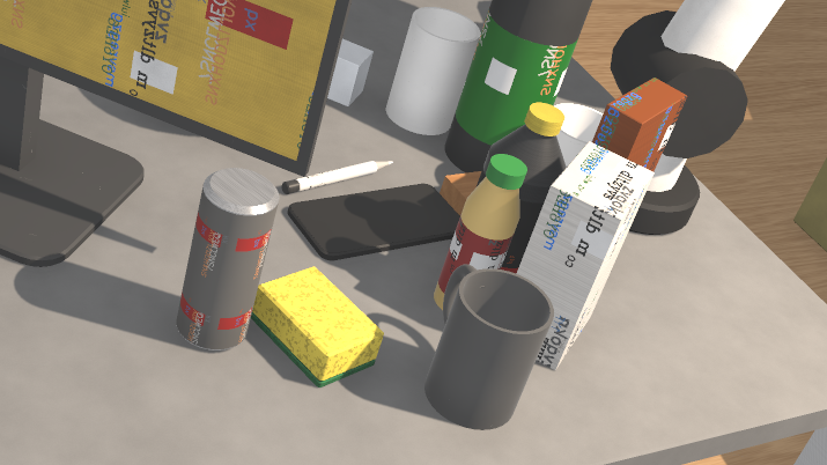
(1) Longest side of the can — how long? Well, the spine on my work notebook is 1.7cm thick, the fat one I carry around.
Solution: ~13.9cm.
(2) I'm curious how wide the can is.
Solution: ~5.2cm.
